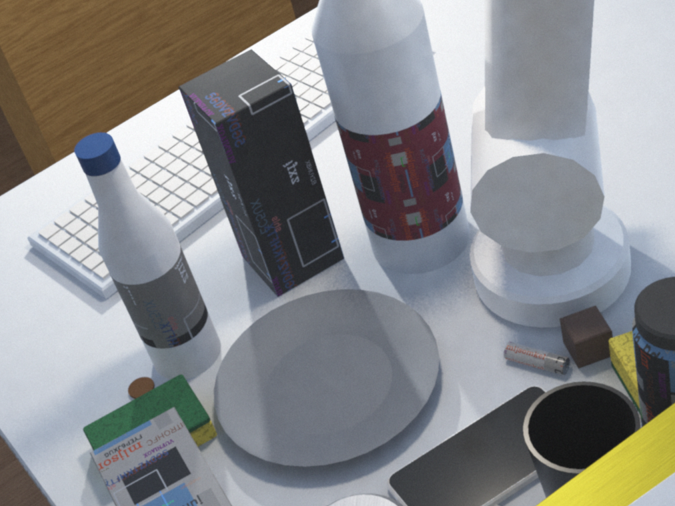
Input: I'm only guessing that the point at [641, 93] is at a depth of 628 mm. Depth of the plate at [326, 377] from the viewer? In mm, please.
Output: 1030 mm
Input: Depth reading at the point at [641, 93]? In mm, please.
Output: 1209 mm
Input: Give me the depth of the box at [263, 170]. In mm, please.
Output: 1034 mm
